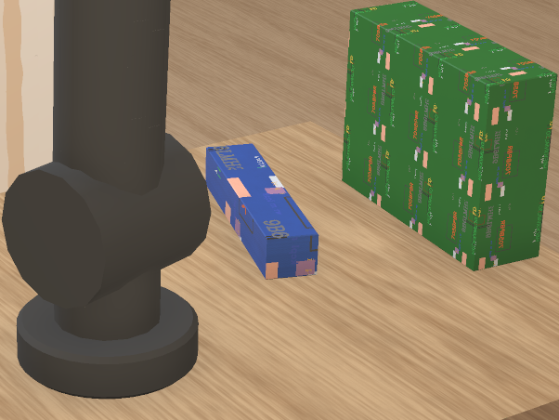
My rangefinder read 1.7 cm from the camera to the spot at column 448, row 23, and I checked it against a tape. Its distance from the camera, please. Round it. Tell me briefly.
It looks closer to 1.7 meters, so I'd double-check that 1.7 cm.
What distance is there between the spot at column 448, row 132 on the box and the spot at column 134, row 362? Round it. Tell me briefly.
Somewhere around 0.4 meters.
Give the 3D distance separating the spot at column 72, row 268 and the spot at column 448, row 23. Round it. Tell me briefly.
Just about 0.5 meters.
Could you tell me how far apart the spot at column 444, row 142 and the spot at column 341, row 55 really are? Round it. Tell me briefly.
Just about 2.7 meters.
